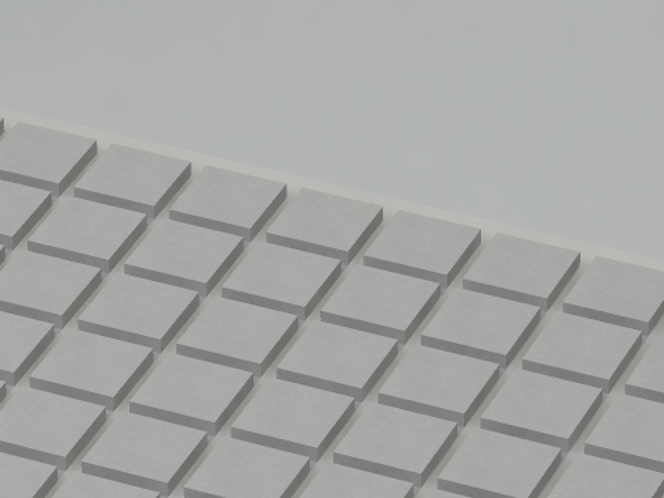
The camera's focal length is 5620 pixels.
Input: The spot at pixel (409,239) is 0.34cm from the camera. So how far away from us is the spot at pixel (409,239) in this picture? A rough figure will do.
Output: That 0.34cm doesn't fit this picture. I'd estimate 100cm.
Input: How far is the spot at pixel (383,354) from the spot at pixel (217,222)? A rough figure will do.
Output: ~5cm
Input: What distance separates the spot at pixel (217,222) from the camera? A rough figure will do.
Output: ~101cm
